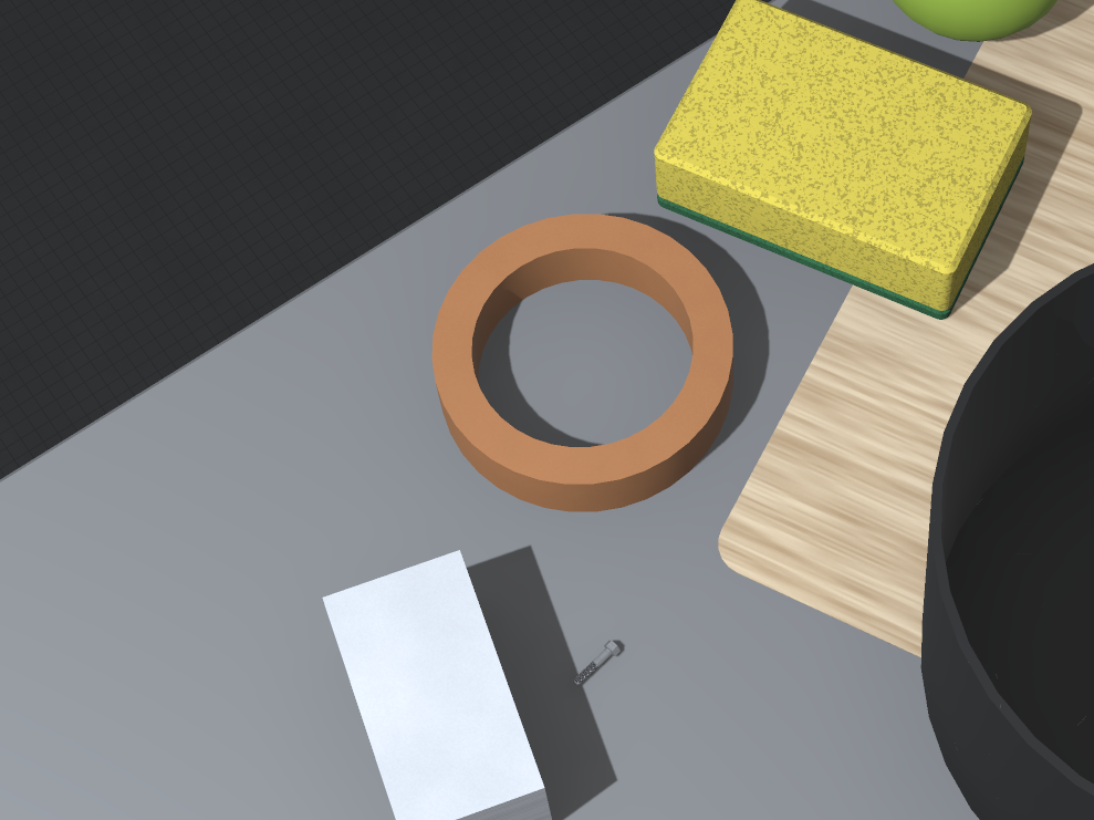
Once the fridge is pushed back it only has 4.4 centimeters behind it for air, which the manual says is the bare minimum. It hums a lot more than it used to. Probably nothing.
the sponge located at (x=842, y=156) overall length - 11.8 centimeters.
